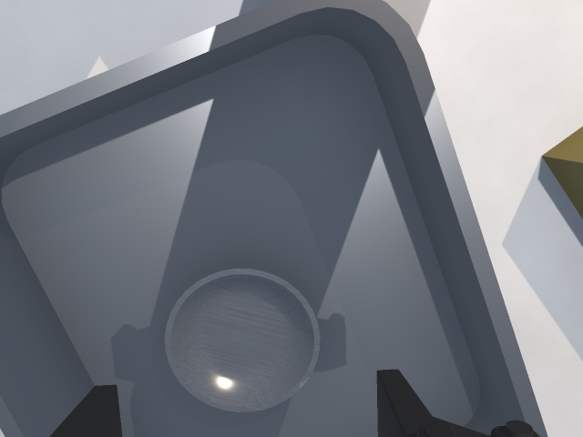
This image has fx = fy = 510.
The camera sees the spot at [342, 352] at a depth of 285mm.
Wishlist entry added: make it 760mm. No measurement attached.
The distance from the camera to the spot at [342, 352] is 285mm.
